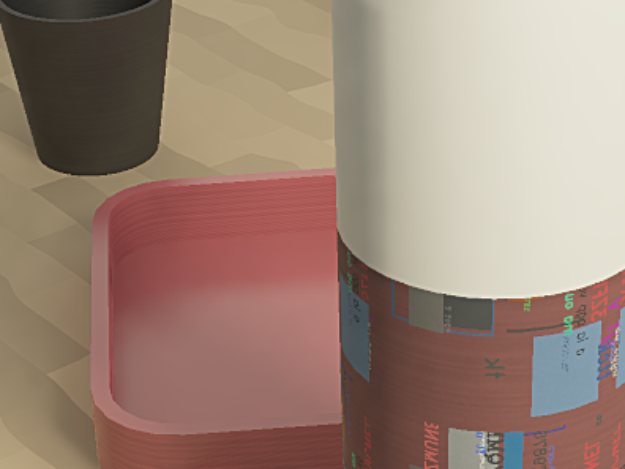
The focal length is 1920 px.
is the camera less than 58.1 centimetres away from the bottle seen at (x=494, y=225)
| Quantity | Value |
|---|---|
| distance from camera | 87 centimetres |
nope

